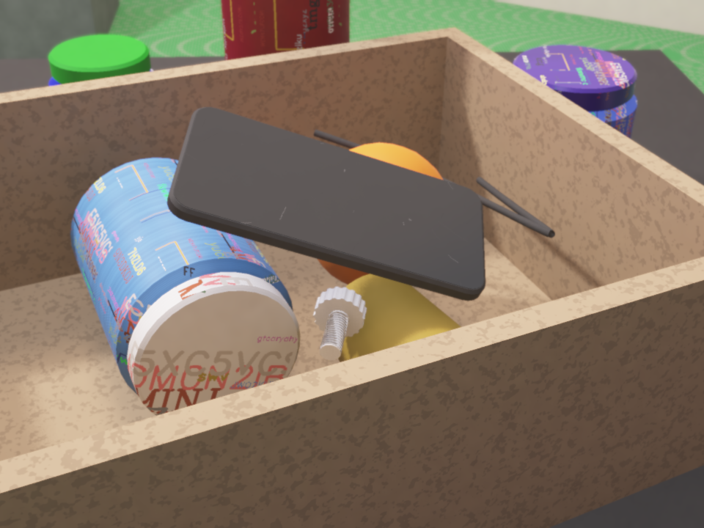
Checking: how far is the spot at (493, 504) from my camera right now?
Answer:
0.387m
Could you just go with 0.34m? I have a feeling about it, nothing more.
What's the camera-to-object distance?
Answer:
0.387m
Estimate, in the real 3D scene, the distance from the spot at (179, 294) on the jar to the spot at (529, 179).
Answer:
0.234m
